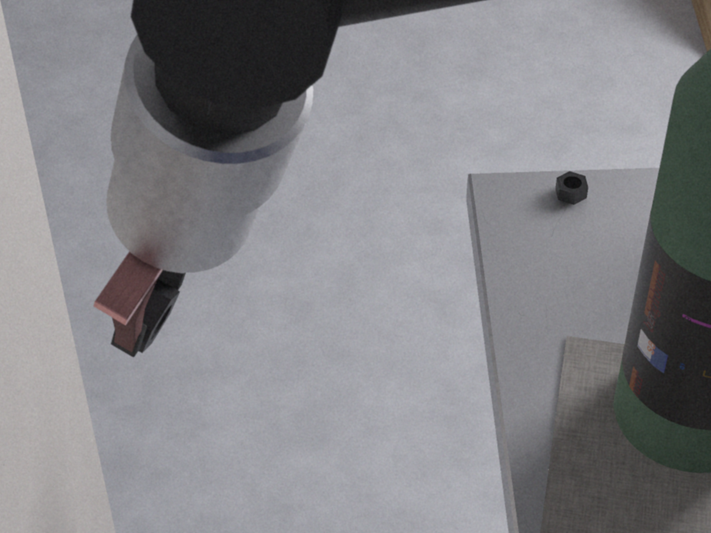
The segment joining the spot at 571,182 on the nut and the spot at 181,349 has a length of 115.3cm.
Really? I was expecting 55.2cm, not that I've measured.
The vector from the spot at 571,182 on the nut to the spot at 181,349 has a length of 115.3cm.
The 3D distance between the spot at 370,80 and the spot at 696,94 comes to 178.5cm.
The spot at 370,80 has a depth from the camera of 247.5cm.
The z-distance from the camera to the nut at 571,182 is 101.9cm.
